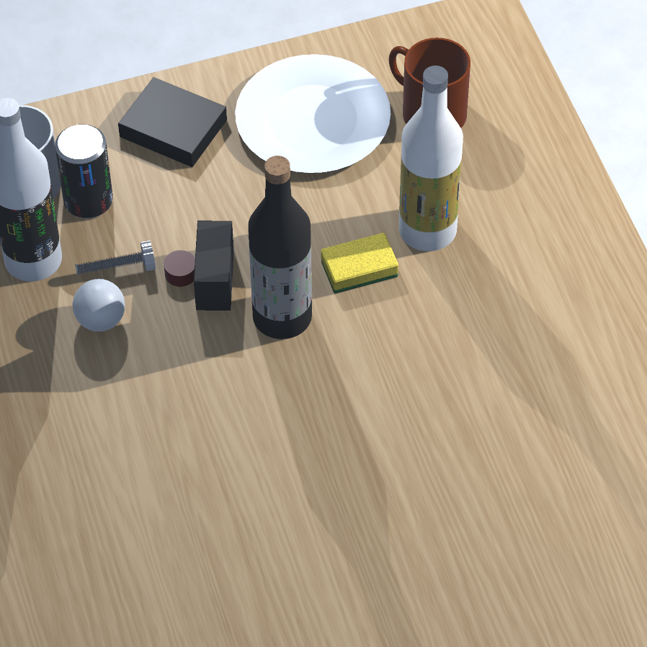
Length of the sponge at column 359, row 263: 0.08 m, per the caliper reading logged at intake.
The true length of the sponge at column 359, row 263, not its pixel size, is 0.08 m.
